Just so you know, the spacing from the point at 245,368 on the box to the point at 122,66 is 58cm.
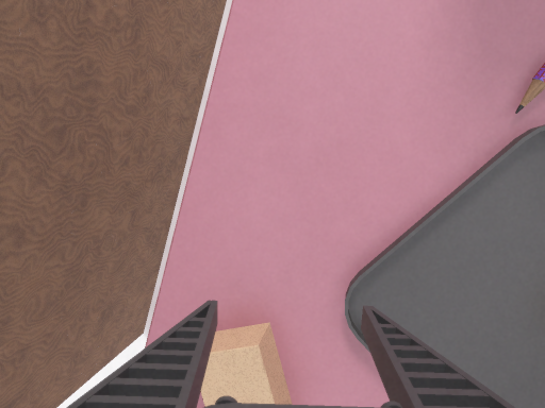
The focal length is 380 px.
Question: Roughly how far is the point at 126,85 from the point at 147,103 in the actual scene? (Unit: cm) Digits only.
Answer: 8.4

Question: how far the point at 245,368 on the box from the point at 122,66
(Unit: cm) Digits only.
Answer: 58

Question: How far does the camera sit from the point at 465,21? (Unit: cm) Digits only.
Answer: 22.1

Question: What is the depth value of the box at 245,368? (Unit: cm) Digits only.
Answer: 24.3

